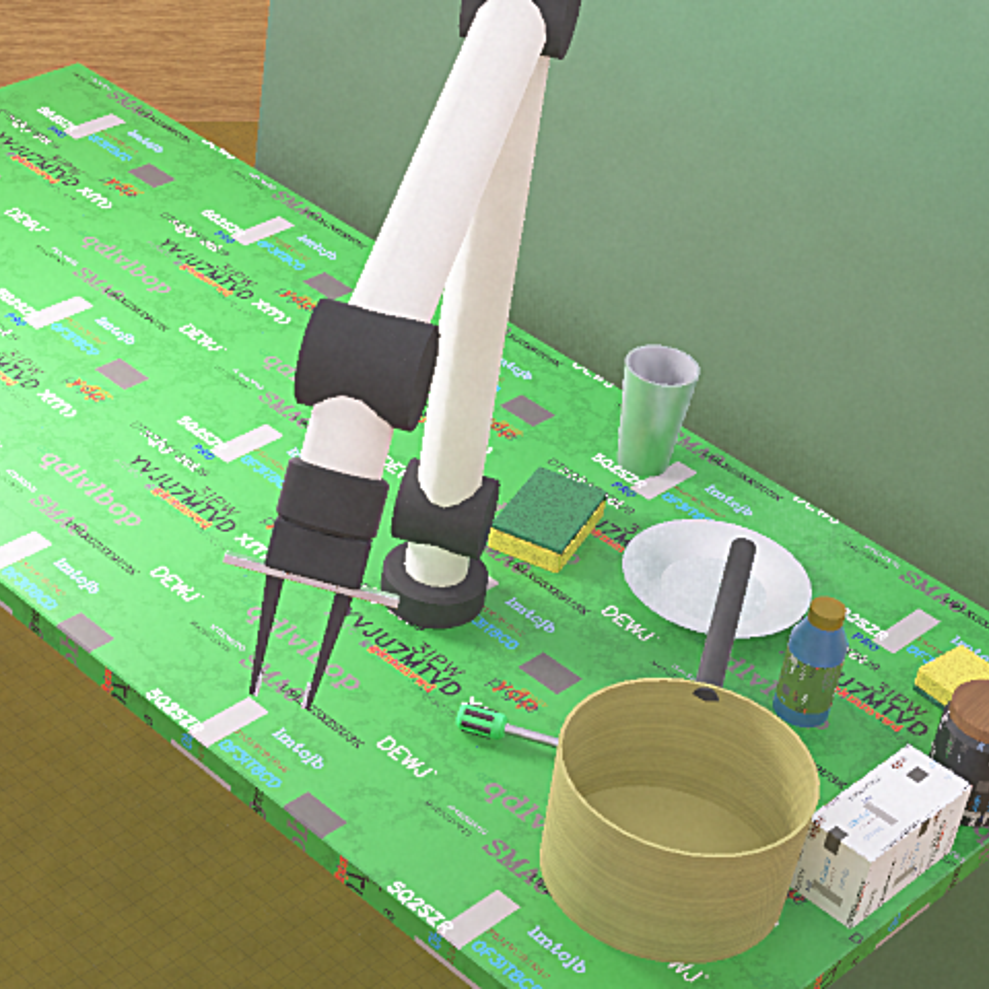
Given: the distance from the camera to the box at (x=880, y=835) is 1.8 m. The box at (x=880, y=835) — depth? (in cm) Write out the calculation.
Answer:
Distance from the camera = 180.0 cm (as stated)
Answer: 180.0 cm
